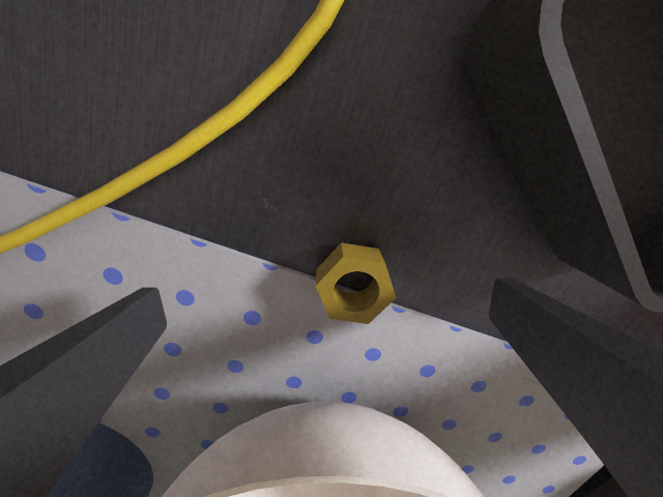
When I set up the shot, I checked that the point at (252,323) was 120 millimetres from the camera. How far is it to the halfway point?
It works out to 60 millimetres.
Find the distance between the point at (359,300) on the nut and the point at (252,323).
I get 45 millimetres.
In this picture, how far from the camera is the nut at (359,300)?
The depth is 110 millimetres.
